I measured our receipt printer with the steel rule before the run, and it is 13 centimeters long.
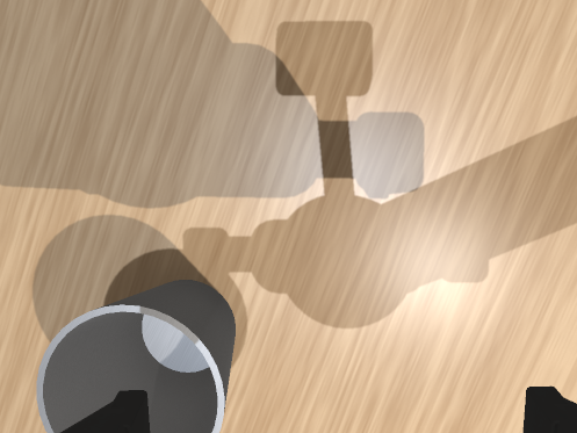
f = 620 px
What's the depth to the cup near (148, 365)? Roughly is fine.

35 centimeters

